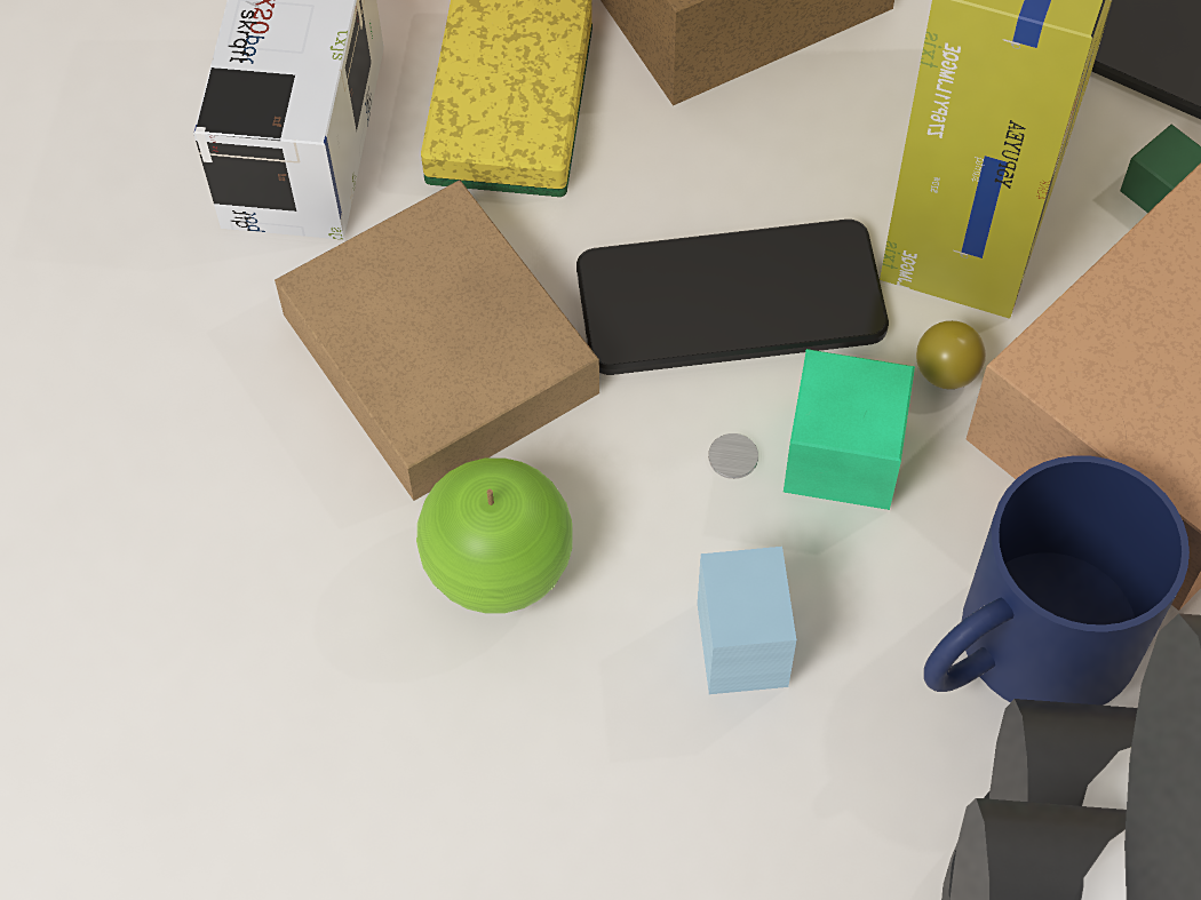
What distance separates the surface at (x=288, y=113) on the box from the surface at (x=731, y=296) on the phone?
22.5 cm
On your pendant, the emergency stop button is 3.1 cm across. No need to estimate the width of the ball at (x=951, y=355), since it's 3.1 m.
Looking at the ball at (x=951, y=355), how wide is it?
3.1 m can't be right. It looks like about 3.1 cm.
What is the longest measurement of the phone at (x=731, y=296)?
14.3 cm
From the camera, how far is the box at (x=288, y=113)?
101.1 cm
